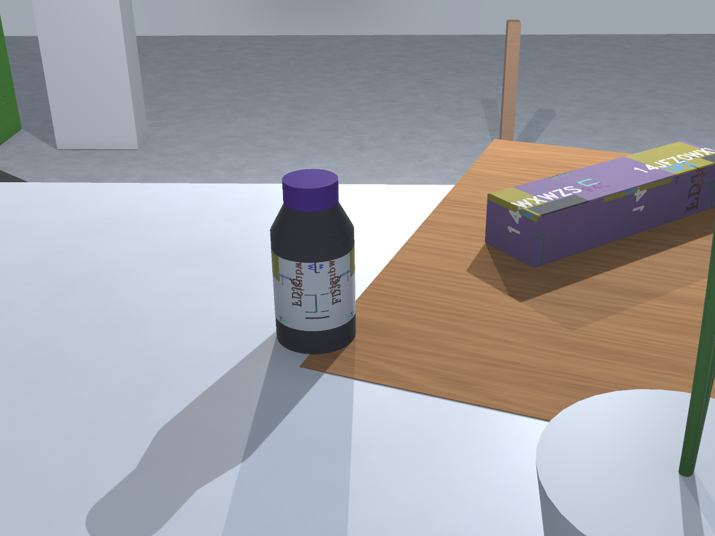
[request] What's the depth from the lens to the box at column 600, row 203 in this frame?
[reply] around 595 millimeters
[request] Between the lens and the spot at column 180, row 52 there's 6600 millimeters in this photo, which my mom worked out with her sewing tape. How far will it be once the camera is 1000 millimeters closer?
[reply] 5600 millimeters
